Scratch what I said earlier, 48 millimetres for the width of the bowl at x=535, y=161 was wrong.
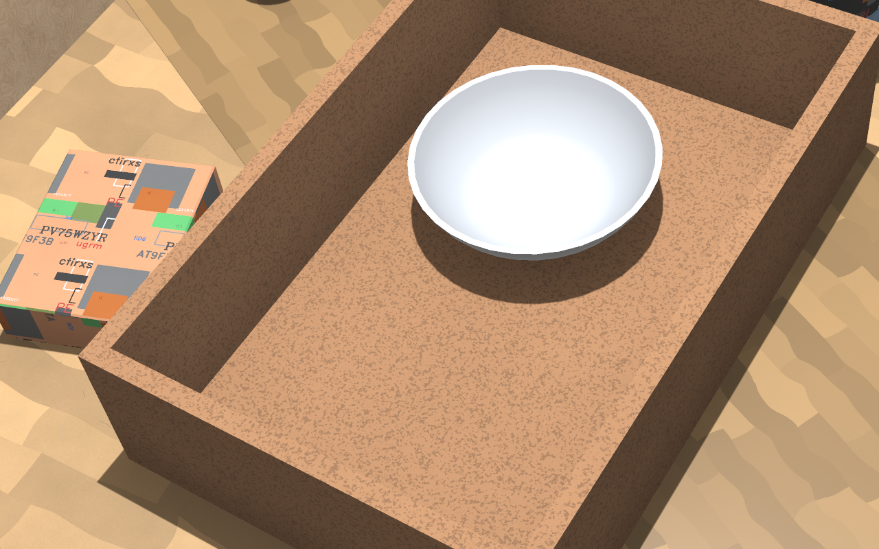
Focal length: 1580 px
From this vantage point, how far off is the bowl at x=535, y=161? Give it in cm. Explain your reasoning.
Real span: about 11.2 cm
Endpoints: (407, 162), (661, 162)
Apparent span = 661 - 407 = 254 px
Distance = focal length * real span / apparent span = 1580 * 11.2 / 254 = 69.7 cm
